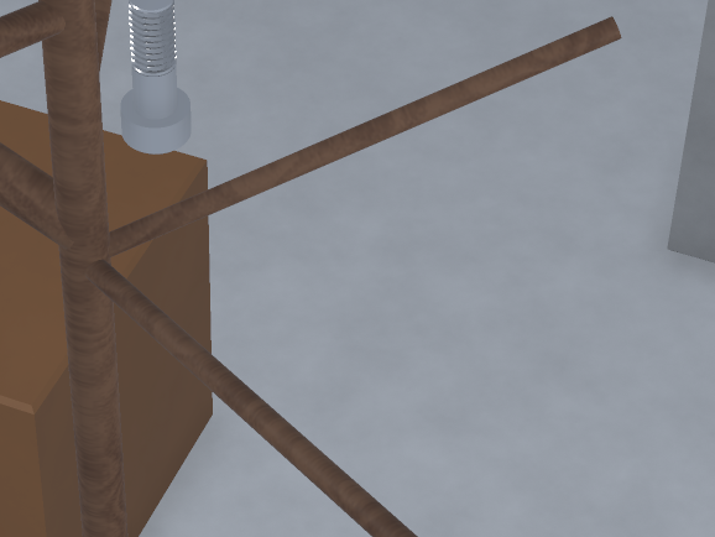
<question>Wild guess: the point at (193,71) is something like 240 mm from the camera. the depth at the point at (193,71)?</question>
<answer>~2399 mm</answer>
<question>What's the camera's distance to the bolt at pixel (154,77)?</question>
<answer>~615 mm</answer>
